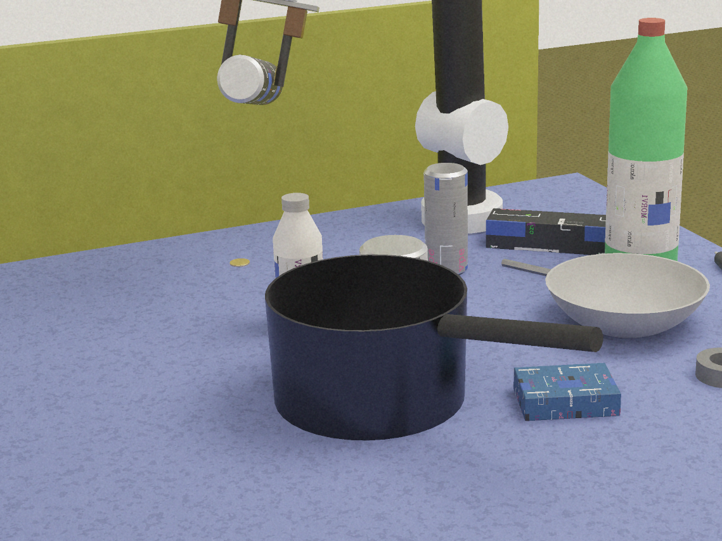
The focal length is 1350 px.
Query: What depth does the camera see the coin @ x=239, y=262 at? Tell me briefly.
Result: The camera is 1.73 metres from the coin @ x=239, y=262.
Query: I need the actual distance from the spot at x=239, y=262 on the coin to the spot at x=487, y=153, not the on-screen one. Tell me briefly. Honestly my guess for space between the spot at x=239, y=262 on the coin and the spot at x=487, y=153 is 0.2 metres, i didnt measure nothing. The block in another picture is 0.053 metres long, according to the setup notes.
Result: They're about 0.36 metres apart.
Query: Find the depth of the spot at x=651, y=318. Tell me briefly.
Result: Estimated at 1.42 metres.
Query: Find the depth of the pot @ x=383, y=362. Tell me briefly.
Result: 1.25 metres from the camera.
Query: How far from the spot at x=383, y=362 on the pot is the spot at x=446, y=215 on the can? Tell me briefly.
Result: About 0.42 metres, straight-line.
